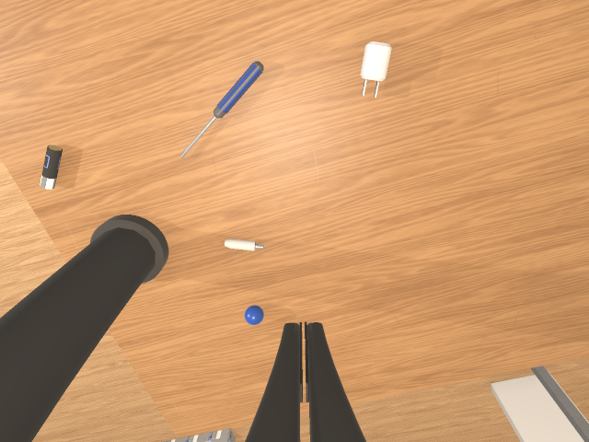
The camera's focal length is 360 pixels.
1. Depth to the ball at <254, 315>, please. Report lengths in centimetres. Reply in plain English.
47 cm.
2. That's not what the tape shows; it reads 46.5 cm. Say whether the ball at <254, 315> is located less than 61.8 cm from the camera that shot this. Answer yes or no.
yes
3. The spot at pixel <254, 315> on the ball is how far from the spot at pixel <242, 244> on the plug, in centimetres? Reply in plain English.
Straight line: 9.8 cm.
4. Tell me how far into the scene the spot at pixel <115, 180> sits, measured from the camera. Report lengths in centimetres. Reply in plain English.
Depth: 42.4 cm.
